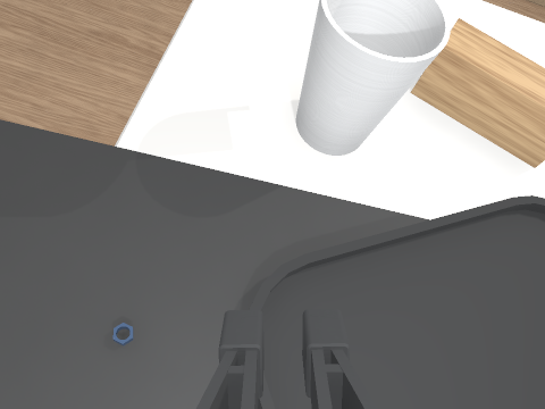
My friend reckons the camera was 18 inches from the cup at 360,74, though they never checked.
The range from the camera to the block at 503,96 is 13.5 inches.
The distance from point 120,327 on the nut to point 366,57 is 7.4 inches.
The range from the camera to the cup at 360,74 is 10.2 inches.
